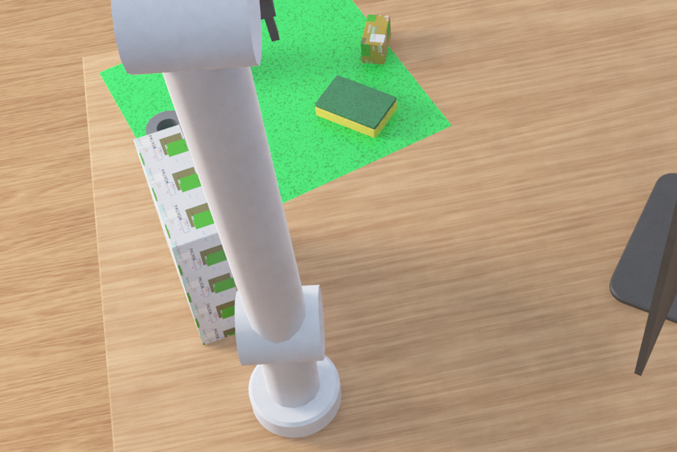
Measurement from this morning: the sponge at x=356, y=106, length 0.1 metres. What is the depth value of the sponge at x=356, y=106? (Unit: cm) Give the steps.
Actual size: about 10.0 cm, as given
Edges: (323, 93), (389, 118)
Size in pixels = sqrt((389 - 323)^2 + (118 - 93)^2) = 71 px
Focal length: about 1210 px
Distance from the camera = focal length * actual size / size in pixels = 1210 * 10.0 / 71 = 170.4 cm
